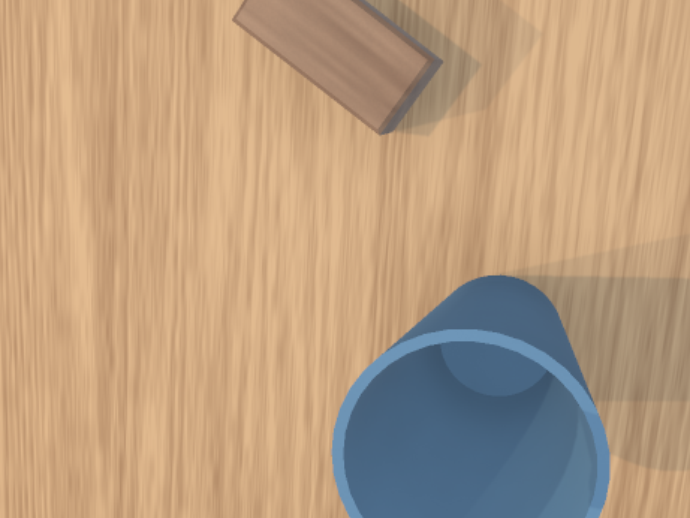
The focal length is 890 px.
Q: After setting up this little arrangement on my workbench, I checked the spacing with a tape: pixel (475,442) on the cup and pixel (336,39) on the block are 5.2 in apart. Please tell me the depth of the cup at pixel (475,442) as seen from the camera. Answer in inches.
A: roughly 10.9 in
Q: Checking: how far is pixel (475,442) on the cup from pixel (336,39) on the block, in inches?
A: 5.2 in
